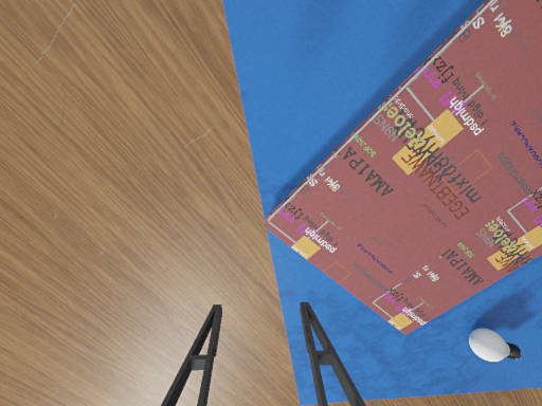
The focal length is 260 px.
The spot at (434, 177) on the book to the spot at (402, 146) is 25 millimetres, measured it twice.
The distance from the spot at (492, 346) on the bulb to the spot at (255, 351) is 167 millimetres.
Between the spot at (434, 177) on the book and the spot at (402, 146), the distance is 25 millimetres.
